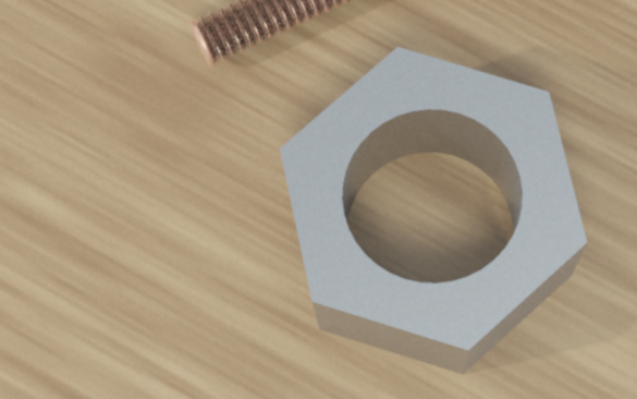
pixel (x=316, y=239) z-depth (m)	0.22
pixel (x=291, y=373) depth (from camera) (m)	0.24
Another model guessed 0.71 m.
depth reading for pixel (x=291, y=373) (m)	0.24
